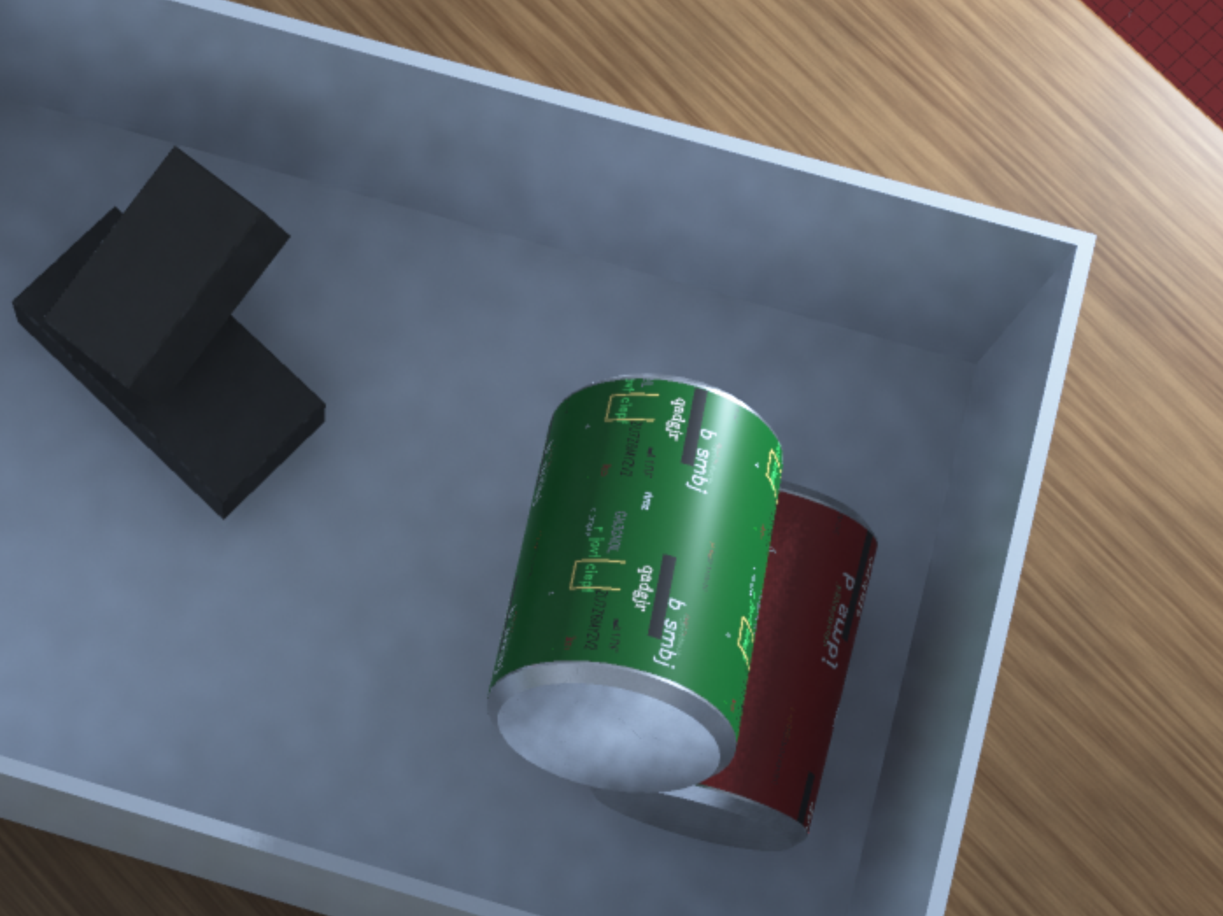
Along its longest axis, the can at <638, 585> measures 12.6 centimeters.
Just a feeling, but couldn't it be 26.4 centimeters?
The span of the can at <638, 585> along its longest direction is 12.6 centimeters.
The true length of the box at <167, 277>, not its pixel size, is 7.4 centimeters.
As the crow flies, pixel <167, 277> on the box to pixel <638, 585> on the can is 20.7 centimeters.
